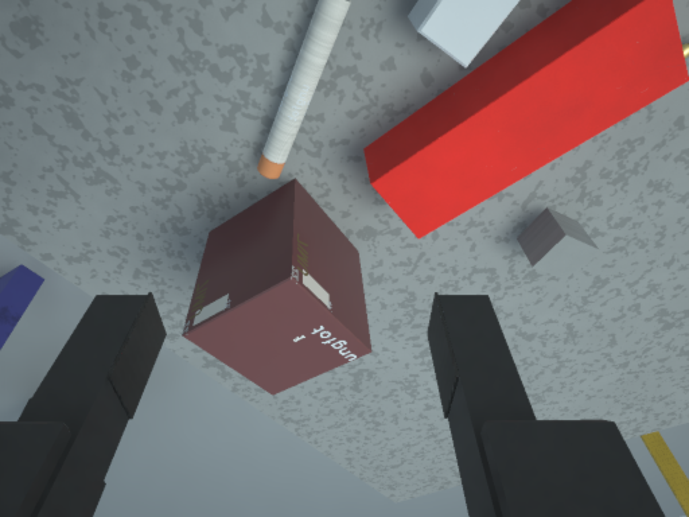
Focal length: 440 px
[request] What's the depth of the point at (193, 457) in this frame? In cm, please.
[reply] about 223.7 cm
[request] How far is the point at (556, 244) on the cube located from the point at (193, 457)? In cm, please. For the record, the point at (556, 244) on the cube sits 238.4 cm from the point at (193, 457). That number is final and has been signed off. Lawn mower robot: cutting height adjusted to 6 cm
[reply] 238.4 cm
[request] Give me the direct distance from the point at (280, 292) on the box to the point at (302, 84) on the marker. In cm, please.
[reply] about 10.3 cm
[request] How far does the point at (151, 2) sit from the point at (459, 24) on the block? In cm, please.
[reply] about 14 cm
